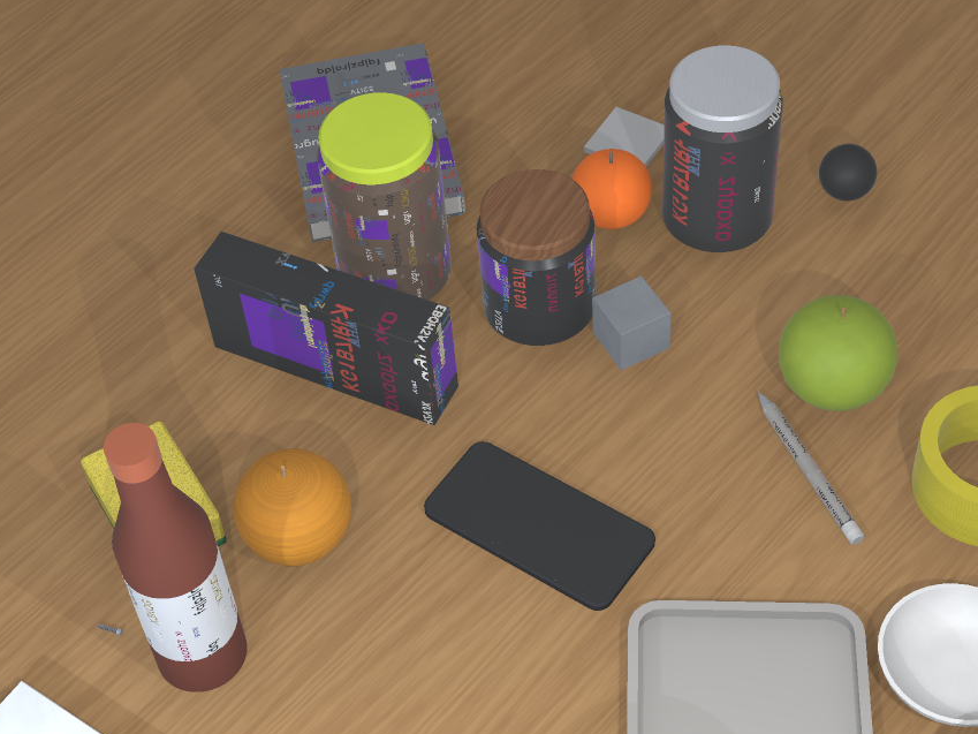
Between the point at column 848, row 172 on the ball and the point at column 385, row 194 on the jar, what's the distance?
0.36 meters
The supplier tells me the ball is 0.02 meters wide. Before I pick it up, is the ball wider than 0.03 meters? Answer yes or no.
no
